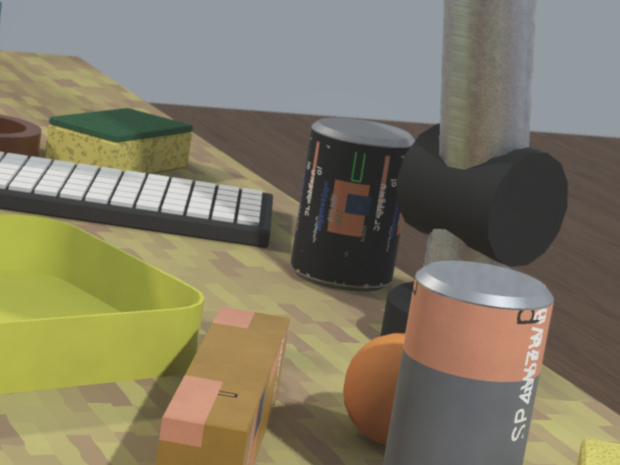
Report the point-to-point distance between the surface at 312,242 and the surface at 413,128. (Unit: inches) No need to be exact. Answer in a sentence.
The segment joining the surface at 312,242 and the surface at 413,128 has a length of 196 in.
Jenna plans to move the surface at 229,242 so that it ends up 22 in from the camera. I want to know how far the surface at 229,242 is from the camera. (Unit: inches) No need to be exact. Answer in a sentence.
The surface at 229,242 is at a depth of 52 in.
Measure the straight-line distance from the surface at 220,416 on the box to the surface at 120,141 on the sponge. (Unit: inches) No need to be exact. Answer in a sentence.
The straight-line distance between the surface at 220,416 on the box and the surface at 120,141 on the sponge is 26 in.
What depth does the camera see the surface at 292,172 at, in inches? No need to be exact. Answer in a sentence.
Measured from the camera, the surface at 292,172 is 203 in away.
